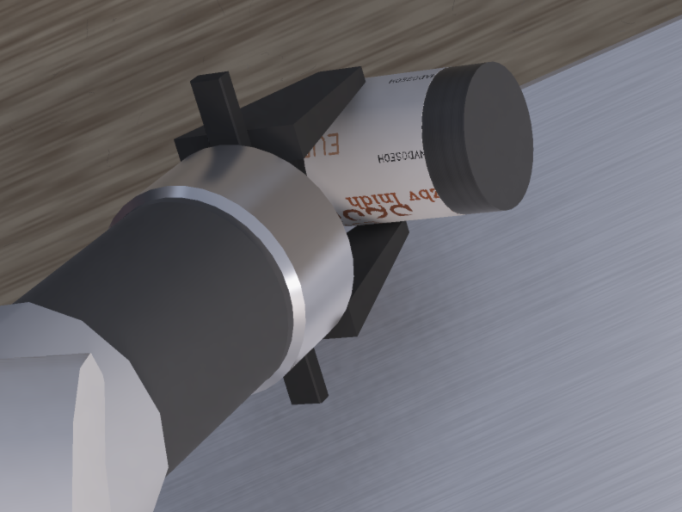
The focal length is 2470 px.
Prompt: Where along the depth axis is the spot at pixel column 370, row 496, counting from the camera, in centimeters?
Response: 102.3cm

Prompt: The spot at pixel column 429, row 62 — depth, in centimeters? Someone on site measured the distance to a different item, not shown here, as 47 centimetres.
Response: 178.5cm

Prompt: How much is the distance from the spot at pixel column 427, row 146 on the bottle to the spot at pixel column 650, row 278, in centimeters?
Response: 28cm

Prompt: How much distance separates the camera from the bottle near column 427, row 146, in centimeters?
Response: 76.9cm

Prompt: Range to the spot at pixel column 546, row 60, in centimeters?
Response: 178.2cm

